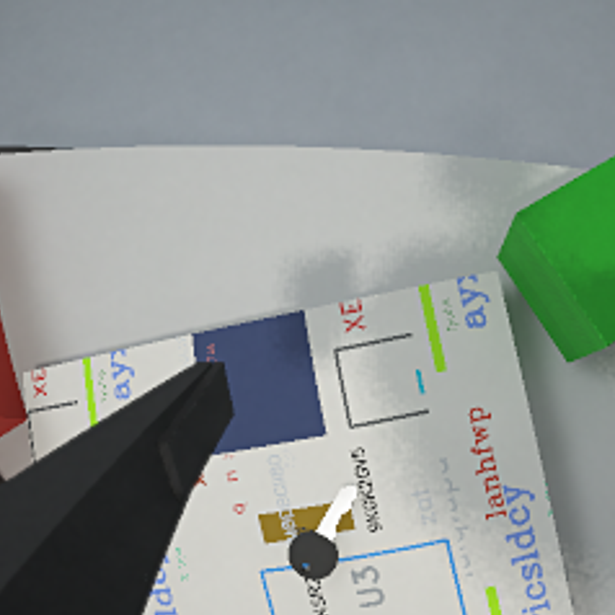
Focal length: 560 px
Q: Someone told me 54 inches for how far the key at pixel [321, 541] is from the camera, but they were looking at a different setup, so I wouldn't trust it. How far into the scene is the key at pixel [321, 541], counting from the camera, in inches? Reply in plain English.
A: About 8.5 inches from the camera.
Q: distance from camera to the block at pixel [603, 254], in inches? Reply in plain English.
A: Somewhere near 6.9 inches.
